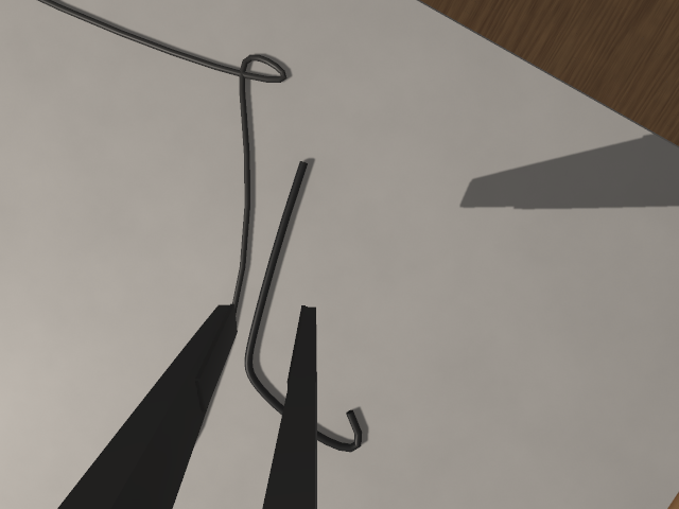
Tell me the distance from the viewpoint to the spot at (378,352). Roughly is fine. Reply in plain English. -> The range from the camera to the spot at (378,352) is 27 centimetres.
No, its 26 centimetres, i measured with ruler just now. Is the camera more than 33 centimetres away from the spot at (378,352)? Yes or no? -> no
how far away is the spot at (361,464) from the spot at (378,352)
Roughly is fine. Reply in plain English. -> A string stretched from the spot at (378,352) to the spot at (361,464) would measure 7 centimetres.
